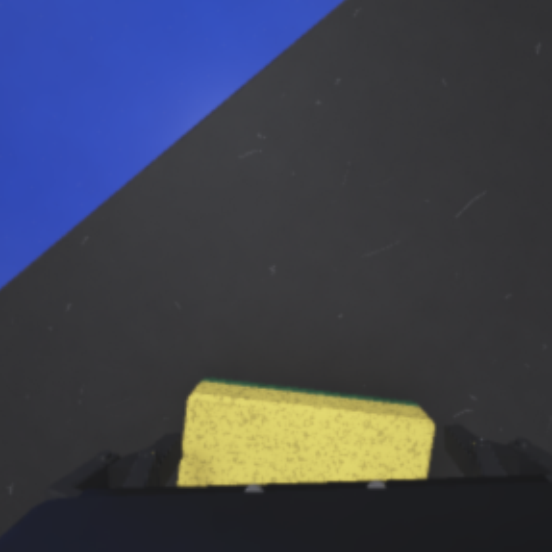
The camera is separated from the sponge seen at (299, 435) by 17.3 cm.
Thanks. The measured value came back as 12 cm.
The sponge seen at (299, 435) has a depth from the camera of 12 cm.
